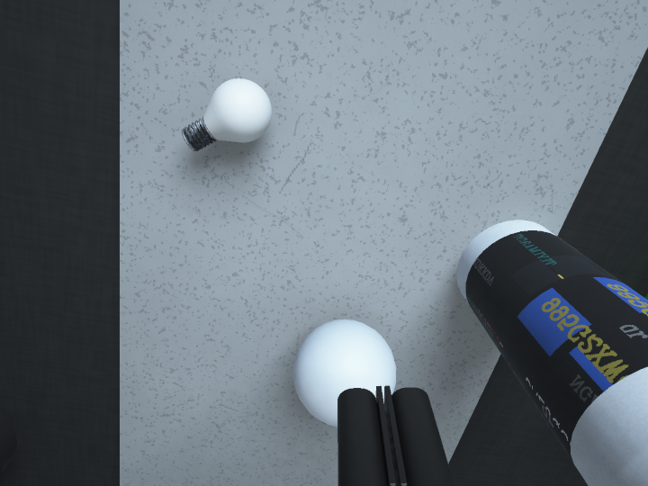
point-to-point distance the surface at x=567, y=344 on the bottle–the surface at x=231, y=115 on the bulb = 155 mm
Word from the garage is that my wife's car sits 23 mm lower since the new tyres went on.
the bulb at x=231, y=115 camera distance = 168 mm
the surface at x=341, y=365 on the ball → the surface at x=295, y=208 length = 84 mm
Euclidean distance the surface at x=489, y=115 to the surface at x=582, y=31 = 52 mm
